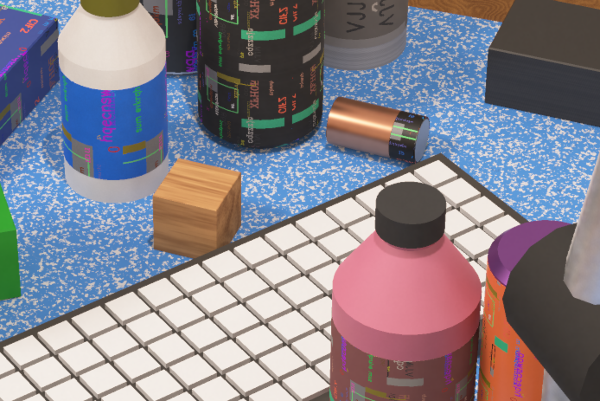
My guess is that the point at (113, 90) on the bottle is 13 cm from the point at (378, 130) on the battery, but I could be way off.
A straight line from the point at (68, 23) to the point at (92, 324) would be 17 cm long.
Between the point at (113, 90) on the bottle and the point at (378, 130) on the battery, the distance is 15 cm.
